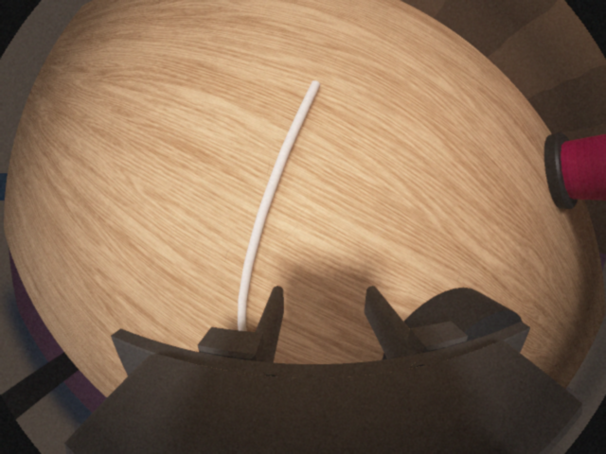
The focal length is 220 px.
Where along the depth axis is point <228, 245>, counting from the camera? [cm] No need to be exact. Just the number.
14
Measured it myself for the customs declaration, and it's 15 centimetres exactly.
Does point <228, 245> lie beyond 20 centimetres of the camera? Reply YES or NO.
NO
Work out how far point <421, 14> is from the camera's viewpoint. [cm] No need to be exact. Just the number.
12
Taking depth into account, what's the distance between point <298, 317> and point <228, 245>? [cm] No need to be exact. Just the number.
8
